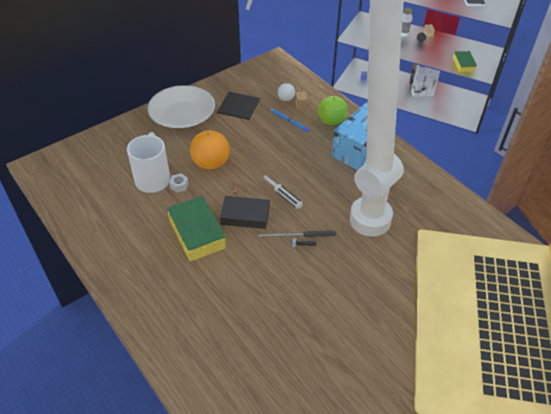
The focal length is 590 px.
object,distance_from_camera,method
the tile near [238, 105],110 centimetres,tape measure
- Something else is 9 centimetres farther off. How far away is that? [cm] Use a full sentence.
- It works out to 119 centimetres.
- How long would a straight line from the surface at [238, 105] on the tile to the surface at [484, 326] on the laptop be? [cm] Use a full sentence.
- Between the surface at [238, 105] on the tile and the surface at [484, 326] on the laptop, the distance is 58.1 centimetres.
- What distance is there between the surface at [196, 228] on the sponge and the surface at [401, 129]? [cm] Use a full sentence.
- The surface at [196, 228] on the sponge and the surface at [401, 129] are 132.3 centimetres apart.
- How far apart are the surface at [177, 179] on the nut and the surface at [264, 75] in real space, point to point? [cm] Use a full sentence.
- A string stretched from the surface at [177, 179] on the nut to the surface at [264, 75] would measure 32.3 centimetres.
